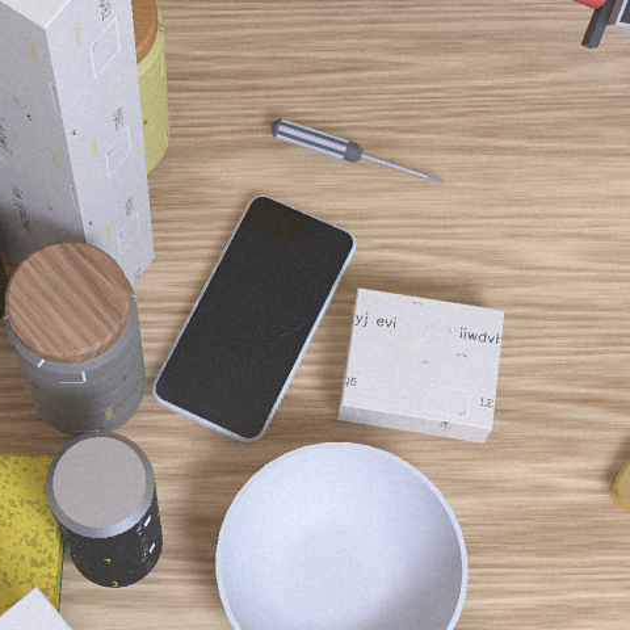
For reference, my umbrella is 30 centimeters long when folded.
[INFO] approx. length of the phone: 14.7 centimeters
